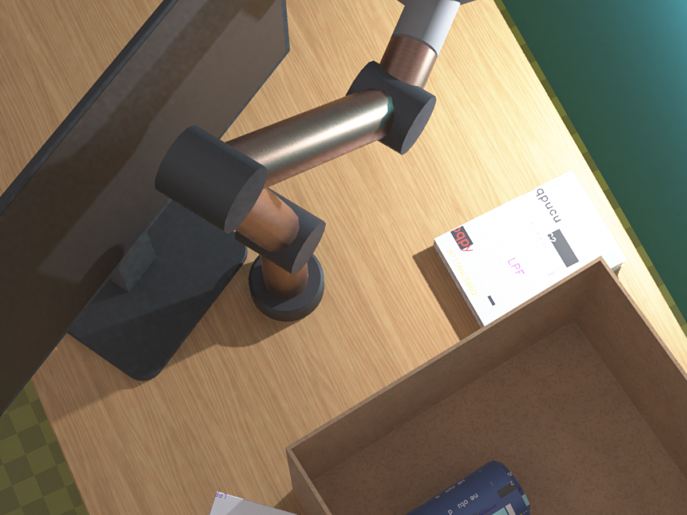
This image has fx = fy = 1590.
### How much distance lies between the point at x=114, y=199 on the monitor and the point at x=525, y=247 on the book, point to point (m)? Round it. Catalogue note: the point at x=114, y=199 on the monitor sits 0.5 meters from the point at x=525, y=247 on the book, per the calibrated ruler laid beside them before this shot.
I get 0.5 meters.

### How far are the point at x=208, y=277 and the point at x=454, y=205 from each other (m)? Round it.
Straight line: 0.3 meters.

